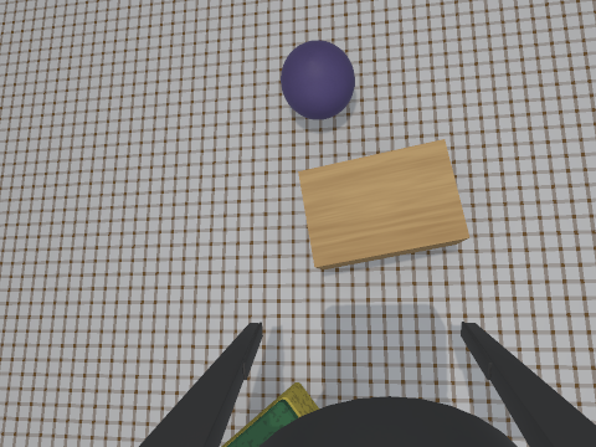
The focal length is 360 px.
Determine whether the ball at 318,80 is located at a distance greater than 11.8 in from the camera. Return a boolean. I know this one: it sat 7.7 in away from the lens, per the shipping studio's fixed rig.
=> False.
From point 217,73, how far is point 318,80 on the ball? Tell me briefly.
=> Straight line: 3.8 in.
